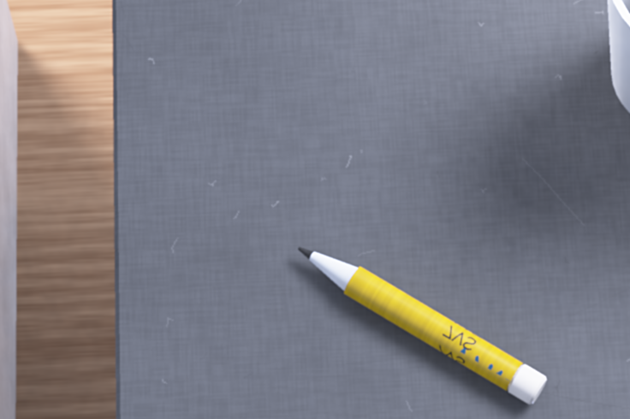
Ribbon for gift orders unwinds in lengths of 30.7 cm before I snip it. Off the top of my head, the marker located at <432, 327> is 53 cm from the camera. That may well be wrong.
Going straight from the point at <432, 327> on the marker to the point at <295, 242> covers 7.4 cm.
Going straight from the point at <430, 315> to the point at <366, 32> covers 14.1 cm.
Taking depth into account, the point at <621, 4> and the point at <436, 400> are 18.5 cm apart.
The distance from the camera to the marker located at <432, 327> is 109.1 cm.
